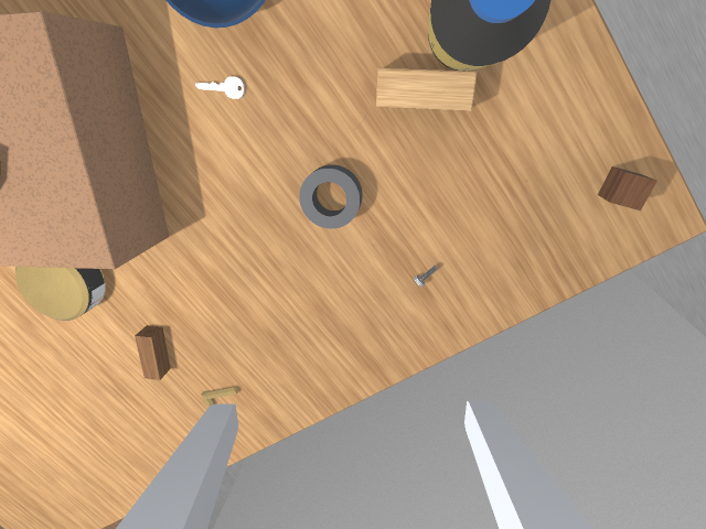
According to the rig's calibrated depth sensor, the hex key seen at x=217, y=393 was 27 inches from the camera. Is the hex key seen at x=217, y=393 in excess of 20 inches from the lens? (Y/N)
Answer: Y
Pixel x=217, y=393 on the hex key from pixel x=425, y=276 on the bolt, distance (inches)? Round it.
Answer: 16
